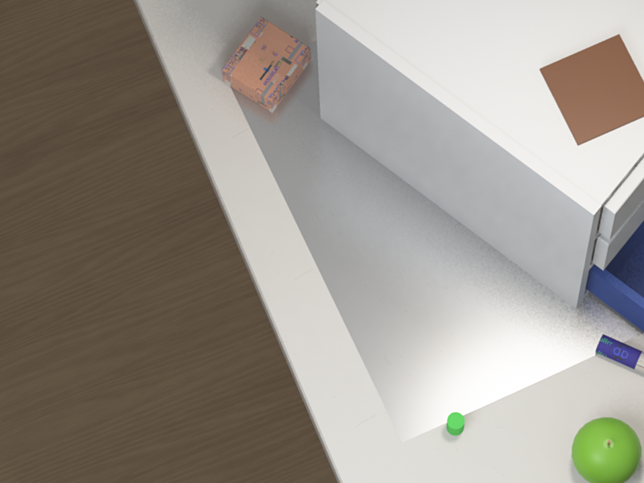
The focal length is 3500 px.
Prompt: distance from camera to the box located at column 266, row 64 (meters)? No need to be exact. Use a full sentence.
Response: The box located at column 266, row 64 sits 3.3 m from the camera.

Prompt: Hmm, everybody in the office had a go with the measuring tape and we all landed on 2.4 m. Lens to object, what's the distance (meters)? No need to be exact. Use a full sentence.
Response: The range from the camera to the box located at column 266, row 64 is 2.4 m.

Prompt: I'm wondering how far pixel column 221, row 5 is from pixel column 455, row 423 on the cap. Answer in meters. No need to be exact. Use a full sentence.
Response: In the real scene, pixel column 455, row 423 on the cap and pixel column 221, row 5 are separated by 0.3 m, point to point.

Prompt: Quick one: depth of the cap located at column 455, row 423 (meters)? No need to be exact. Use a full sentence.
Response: The cap located at column 455, row 423 has a depth from the camera of 2.3 m.

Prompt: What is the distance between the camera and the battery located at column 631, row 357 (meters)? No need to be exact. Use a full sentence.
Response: Along the camera's viewing axis, the battery located at column 631, row 357 is 2.3 m out.

